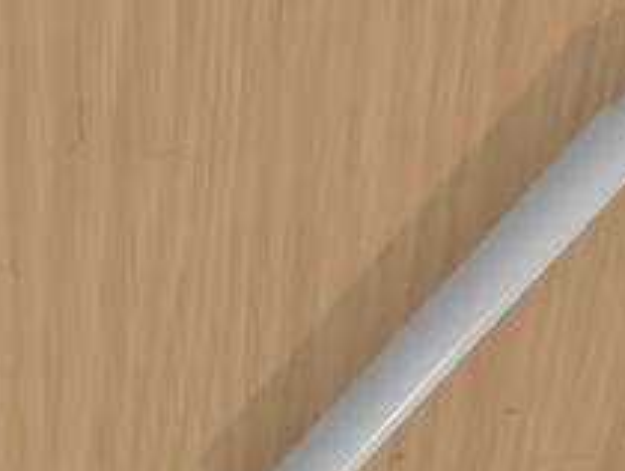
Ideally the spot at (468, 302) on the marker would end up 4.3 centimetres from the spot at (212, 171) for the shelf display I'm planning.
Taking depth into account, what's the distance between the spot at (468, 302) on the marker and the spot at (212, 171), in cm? approx 5.7 centimetres
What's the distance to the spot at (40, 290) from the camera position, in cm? 19.9 centimetres.
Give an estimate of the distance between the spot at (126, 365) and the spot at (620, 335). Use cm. The distance is about 10.8 centimetres.
